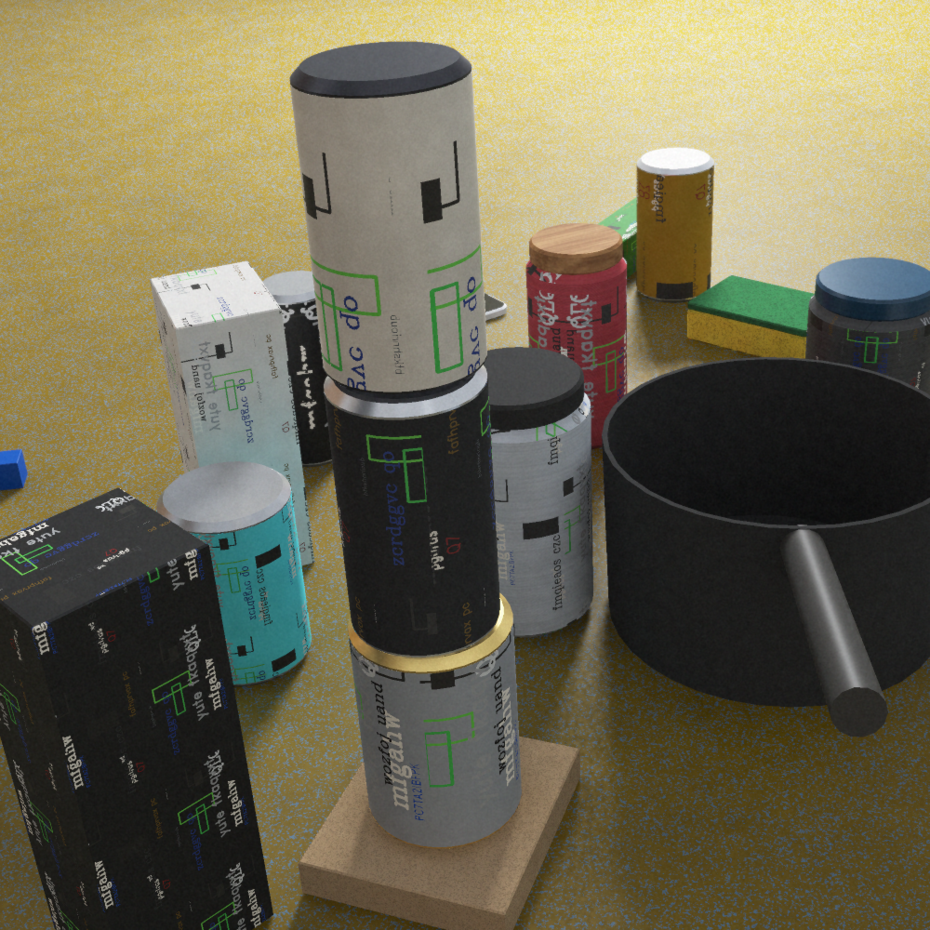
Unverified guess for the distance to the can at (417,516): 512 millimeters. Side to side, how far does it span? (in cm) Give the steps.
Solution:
Depth ≈ 57.8 cm
Endpoints: (339, 520), (494, 509)
Apparent size = sqrt((494 - 339)^2 + (520 - 509)^2) = 155 px
Focal length ≈ 1400 px
True size = depth * apparent size / focal length = 57.8 * 155 / 1400 = 6.4 cm
